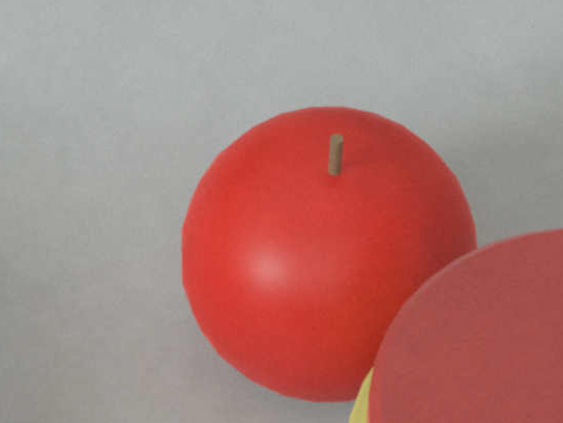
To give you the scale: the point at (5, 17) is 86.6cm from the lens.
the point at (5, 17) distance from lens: 86.6cm
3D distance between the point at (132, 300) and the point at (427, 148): 8.5cm
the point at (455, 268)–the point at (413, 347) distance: 2.1cm
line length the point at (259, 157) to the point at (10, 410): 8.6cm
